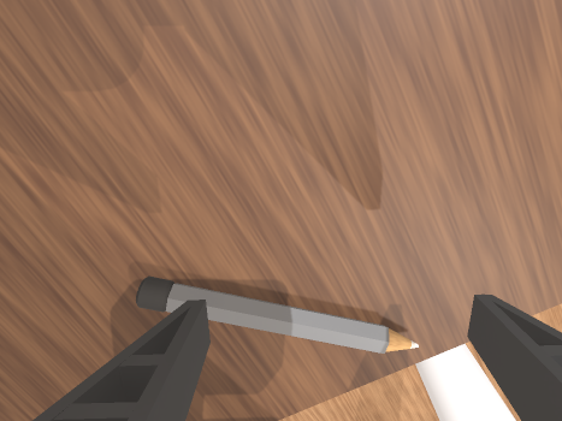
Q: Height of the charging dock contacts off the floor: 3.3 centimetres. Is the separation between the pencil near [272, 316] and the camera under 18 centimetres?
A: Yes.
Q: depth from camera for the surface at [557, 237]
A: 11.2 centimetres.
